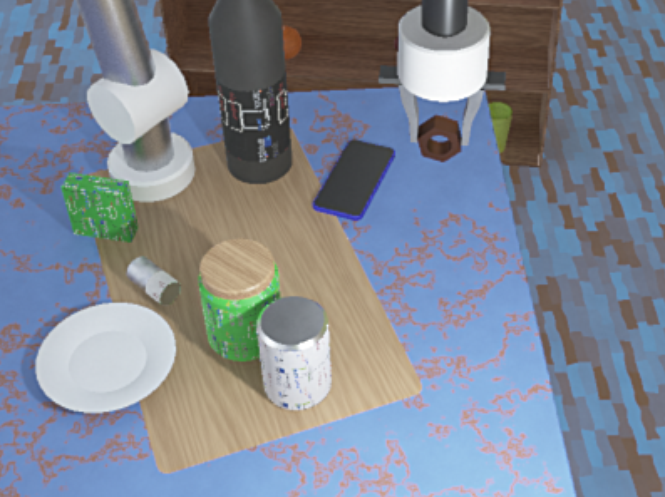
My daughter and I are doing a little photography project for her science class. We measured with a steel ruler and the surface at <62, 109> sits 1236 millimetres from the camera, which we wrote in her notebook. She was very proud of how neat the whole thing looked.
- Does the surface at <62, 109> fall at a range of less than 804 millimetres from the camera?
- no
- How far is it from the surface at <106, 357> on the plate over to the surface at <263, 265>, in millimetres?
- ~172 millimetres
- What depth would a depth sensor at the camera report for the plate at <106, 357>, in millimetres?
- ~987 millimetres
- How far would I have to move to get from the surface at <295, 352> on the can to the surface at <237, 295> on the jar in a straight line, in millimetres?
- ~74 millimetres
